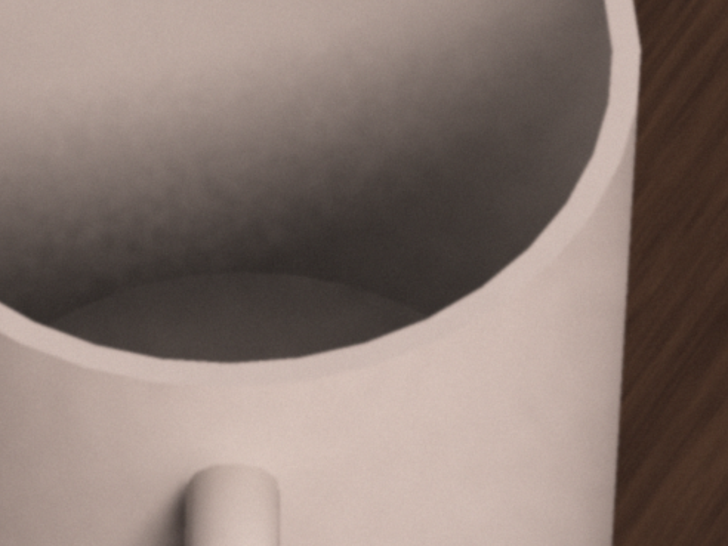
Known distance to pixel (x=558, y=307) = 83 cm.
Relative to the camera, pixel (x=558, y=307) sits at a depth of 83 cm.
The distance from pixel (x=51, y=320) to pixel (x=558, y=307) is 14 cm.
